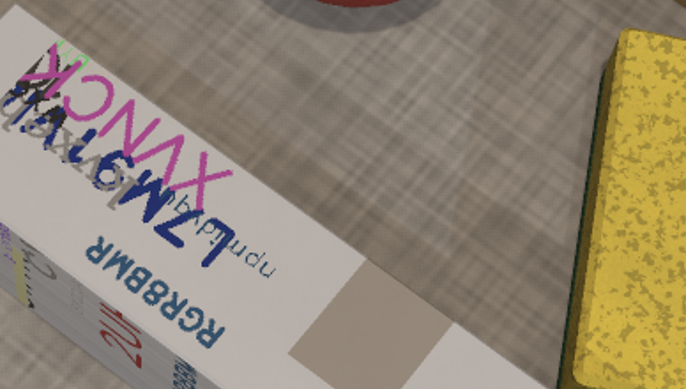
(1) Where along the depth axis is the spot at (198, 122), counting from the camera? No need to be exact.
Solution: The spot at (198, 122) is at a depth of 51 cm.
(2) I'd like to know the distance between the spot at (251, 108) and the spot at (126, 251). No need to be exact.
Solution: The Euclidean distance from the spot at (251, 108) to the spot at (126, 251) measures 8 cm.
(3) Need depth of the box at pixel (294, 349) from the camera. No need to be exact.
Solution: Seen from the camera, the box at pixel (294, 349) lies at a depth of 44 cm.
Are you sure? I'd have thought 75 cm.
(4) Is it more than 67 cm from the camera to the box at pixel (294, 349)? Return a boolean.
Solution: false
